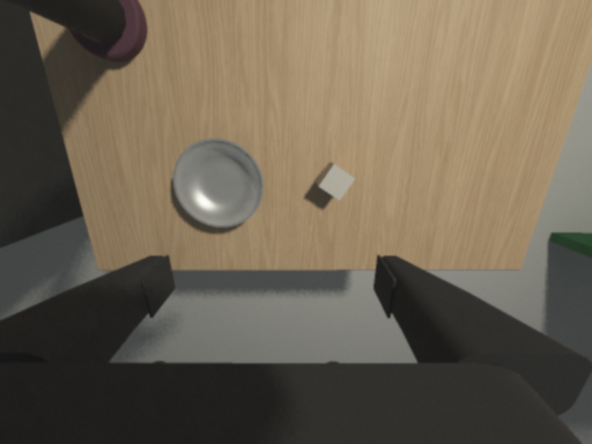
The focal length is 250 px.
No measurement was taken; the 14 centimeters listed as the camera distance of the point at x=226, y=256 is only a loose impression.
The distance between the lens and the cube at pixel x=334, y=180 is 35.7 centimeters.
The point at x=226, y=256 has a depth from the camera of 43.1 centimeters.
